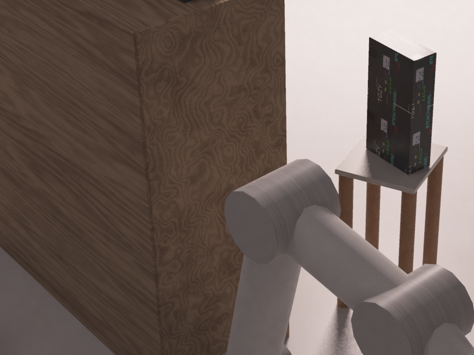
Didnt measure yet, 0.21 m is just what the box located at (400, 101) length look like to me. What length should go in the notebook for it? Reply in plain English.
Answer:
It's 0.18 m long.
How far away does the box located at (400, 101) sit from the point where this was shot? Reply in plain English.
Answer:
1.65 m.
